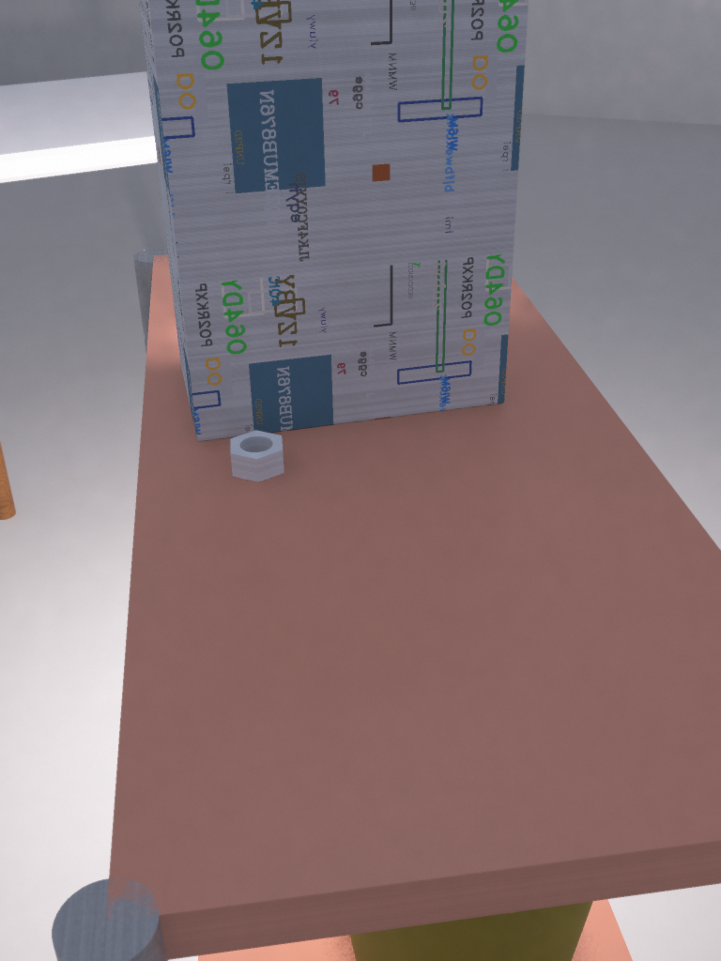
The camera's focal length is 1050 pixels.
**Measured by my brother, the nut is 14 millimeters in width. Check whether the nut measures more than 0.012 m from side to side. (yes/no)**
Yes

